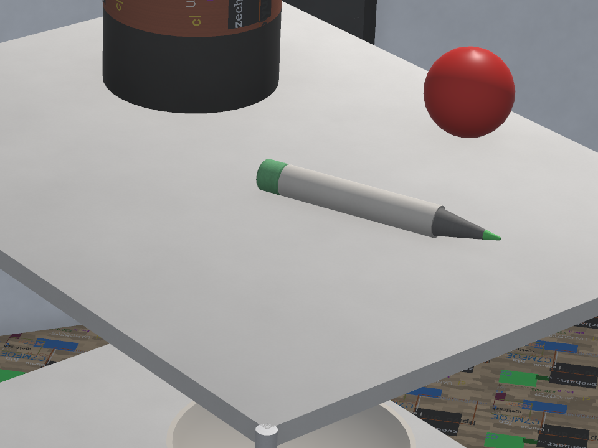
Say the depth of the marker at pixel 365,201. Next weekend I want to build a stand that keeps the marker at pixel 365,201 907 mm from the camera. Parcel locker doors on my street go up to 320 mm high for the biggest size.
The depth is 1069 mm.
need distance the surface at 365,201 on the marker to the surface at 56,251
Around 138 mm, point to point.
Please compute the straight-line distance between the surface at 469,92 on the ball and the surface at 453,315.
It's about 165 mm.
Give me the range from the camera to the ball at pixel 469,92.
Around 1133 mm.
